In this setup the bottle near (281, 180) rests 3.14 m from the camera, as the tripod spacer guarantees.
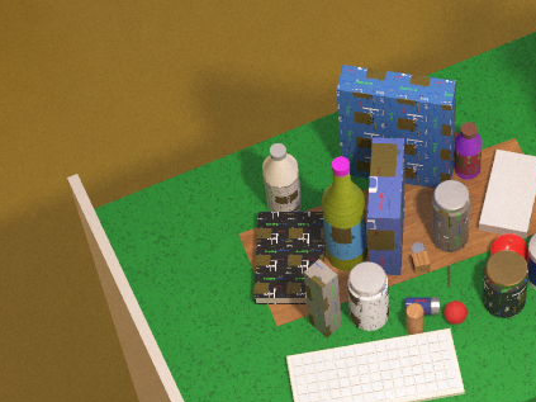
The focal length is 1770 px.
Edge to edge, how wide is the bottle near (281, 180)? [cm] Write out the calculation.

Depth: about 314.0 cm, as given
Opposite edges: (263, 180), (297, 176)
Size in the image = sqrt((297 - 263)^2 + (180 - 176)^2) = 34 px
Real size = depth * size in the image / focal length = 314.0 * 34 / 1770 = 6.0 cm
